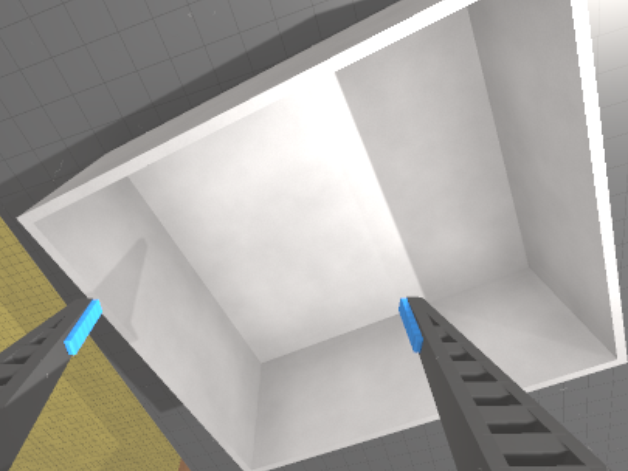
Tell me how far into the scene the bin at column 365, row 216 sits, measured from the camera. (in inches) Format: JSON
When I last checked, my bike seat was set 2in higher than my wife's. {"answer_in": 9.8}
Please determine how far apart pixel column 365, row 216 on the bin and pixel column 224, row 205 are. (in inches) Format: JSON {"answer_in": 3.4}
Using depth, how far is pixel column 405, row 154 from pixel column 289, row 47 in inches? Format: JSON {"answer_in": 3.4}
